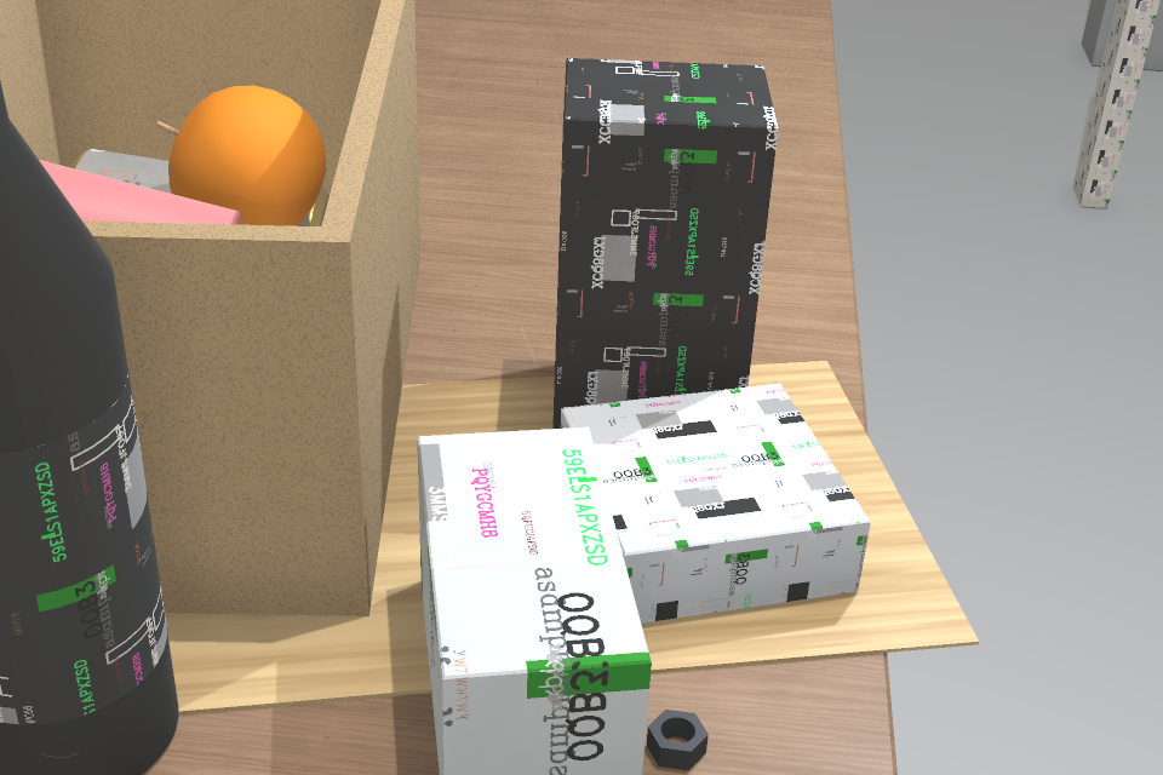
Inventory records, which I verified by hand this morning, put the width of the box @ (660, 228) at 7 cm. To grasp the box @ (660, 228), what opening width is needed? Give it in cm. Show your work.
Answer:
True size ≈ 7.0 cm, as given
There's nothing to calculate: the width is 7.0 cm.
